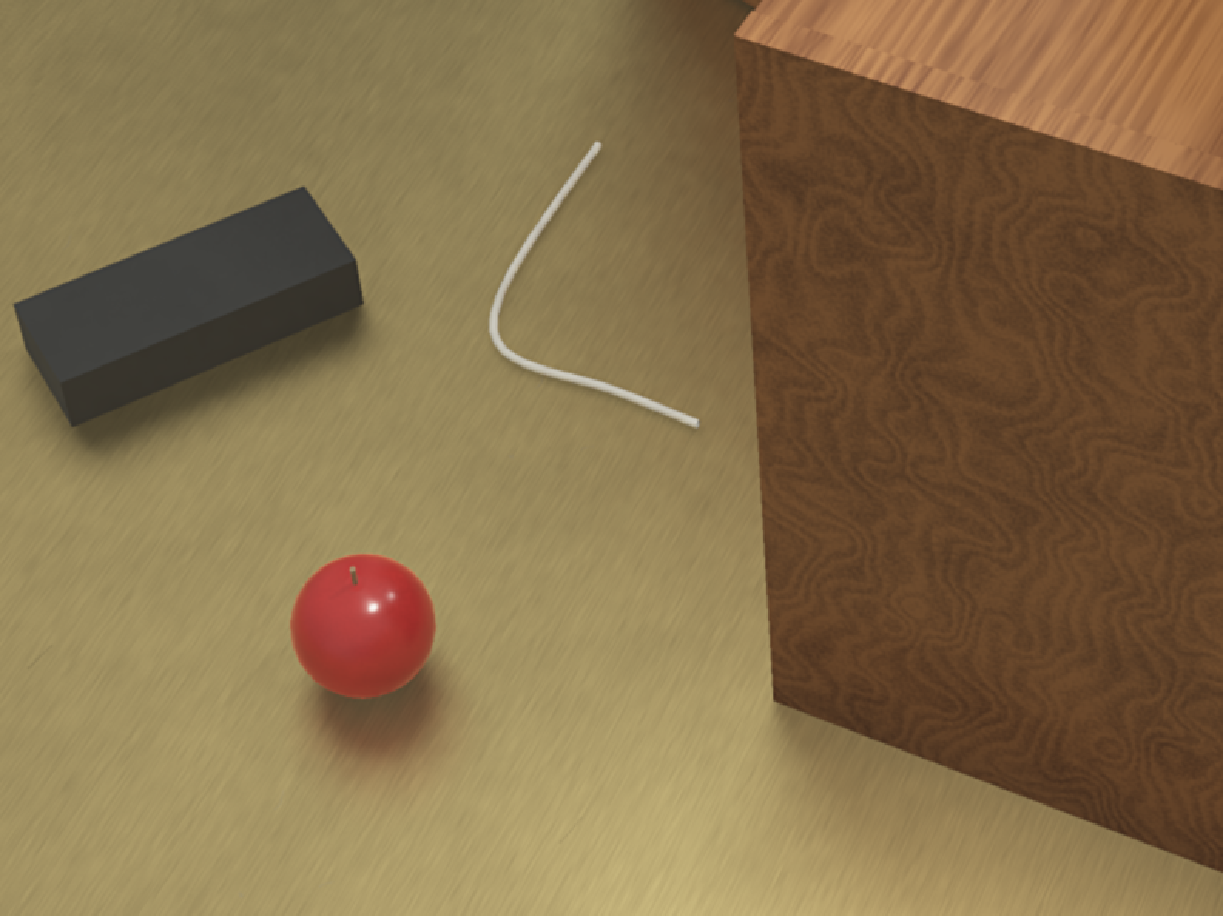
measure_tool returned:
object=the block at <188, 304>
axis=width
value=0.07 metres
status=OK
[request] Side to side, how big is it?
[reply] 0.07 metres
